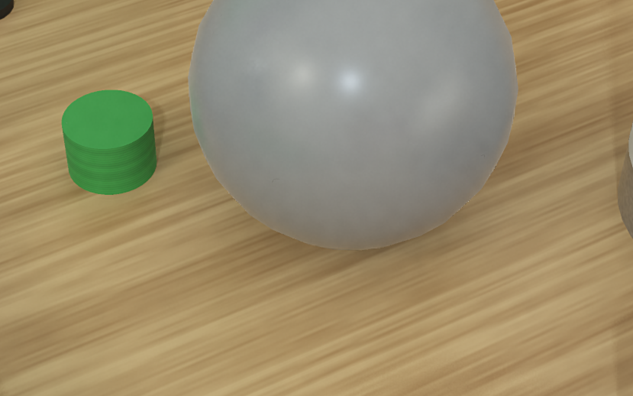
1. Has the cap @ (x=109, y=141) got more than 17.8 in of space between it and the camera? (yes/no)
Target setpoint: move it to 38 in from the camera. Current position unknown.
no
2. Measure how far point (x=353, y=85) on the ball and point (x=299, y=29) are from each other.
Around 0.6 in, point to point.
